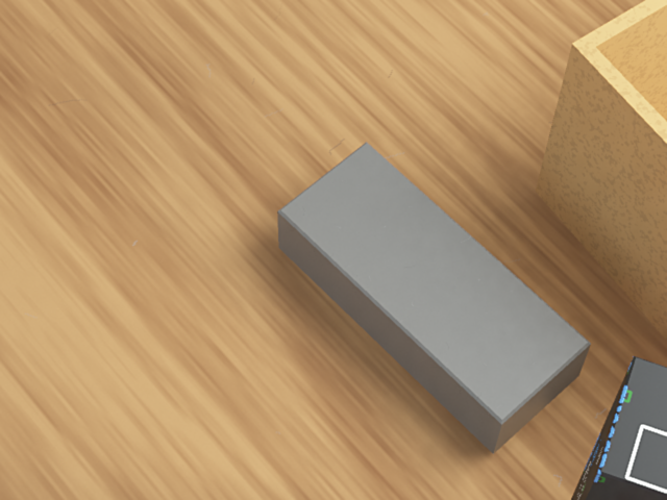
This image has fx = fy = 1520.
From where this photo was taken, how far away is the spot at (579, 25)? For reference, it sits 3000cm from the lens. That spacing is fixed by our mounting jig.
3000cm can't be right. It looks like about 79.5cm.
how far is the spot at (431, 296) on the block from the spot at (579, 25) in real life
20.1cm
